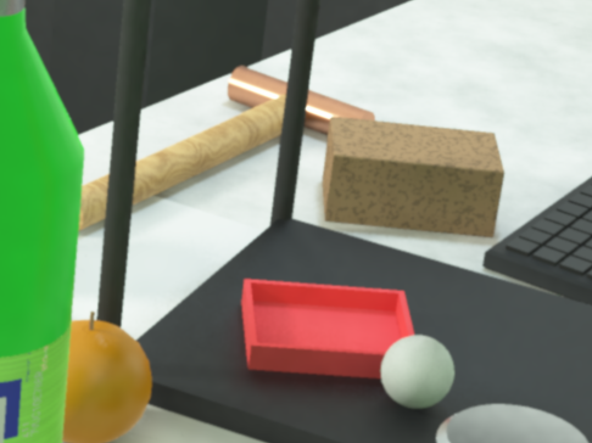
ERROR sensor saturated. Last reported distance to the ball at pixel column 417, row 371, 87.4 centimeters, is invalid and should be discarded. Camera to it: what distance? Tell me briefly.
119.3 centimeters or so.

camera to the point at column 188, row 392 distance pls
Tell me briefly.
Looks like 120.4 centimeters.

